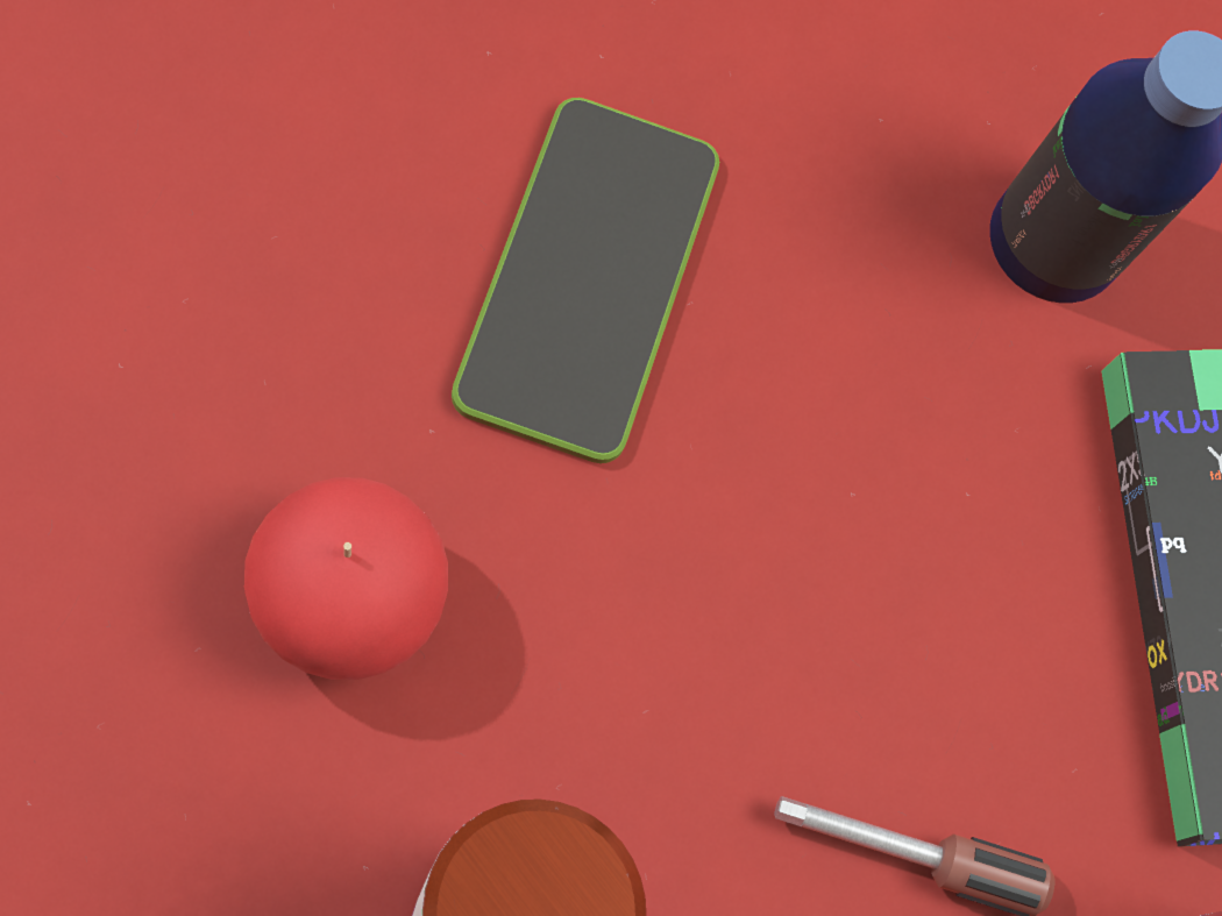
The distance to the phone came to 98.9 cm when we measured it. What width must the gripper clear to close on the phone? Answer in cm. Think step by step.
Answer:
Distance ≈ 98.9 cm (as stated)
Endpoints: (503, 250), (671, 309)
Apparent span = √((671 − 503)² + (309 − 250)²) = 178 px
Focal length ≈ 1930 px
Physical span = distance × apparent span ÷ focal length = 98.9 × 178 ÷ 1930 = 9.1 cm
